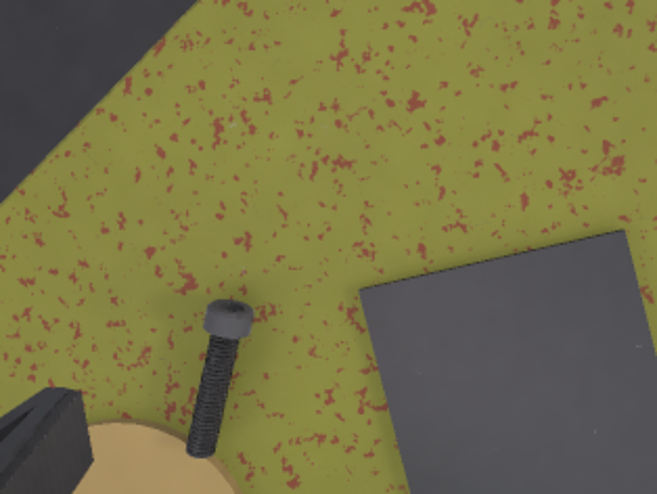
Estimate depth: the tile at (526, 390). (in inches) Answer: 8.6
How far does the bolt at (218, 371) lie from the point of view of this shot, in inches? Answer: 9.3
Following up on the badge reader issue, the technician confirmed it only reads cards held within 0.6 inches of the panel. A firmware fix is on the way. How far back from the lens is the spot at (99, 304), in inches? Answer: 10.1
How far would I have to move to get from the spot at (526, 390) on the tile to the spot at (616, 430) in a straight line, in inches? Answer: 1.2
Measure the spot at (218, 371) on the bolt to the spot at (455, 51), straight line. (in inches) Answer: 5.1
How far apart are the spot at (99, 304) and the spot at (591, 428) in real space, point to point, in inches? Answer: 6.8
